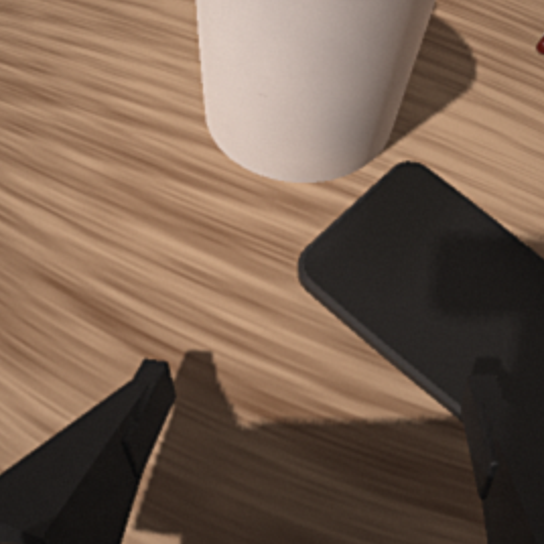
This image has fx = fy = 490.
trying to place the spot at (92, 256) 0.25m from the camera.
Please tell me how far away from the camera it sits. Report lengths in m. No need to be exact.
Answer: approximately 0.18m
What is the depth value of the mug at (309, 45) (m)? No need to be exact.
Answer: approximately 0.13m
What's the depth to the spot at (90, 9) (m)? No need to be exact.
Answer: approximately 0.24m
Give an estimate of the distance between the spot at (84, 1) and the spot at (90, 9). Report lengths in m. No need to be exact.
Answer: approximately 0.01m
